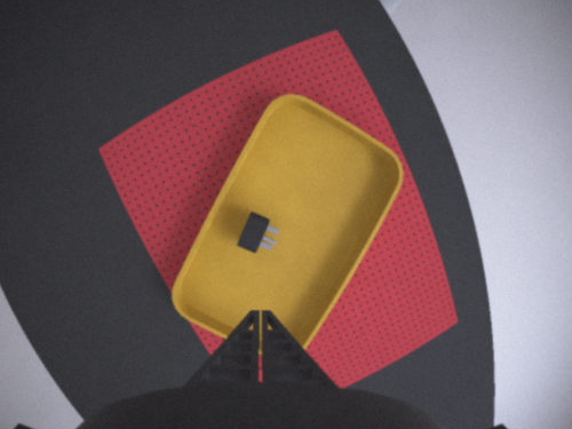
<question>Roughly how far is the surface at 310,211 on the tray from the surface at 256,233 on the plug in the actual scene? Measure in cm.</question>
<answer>8.1 cm.</answer>
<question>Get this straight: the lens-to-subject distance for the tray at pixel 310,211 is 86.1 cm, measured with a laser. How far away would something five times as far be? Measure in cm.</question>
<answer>430.5 cm.</answer>
